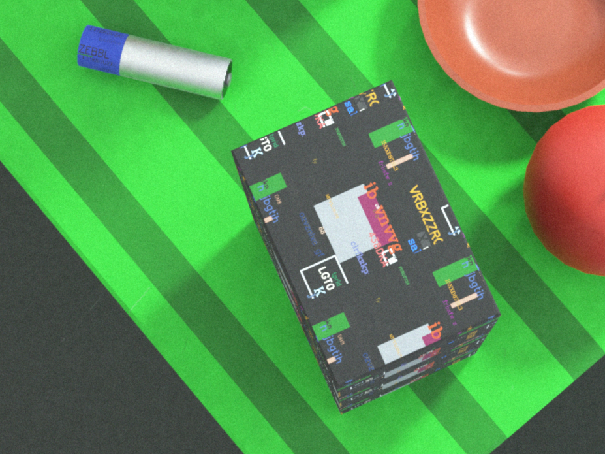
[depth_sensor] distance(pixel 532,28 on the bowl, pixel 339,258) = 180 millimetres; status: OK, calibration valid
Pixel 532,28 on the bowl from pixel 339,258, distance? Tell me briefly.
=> Straight-line distance, pixel 532,28 on the bowl to pixel 339,258: 180 millimetres.
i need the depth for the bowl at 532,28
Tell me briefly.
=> The bowl at 532,28 has a depth from the camera of 701 millimetres.
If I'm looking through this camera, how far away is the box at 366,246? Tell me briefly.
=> The z-distance from the camera to the box at 366,246 is 564 millimetres.
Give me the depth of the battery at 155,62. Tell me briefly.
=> The battery at 155,62 sits 691 millimetres from the camera.
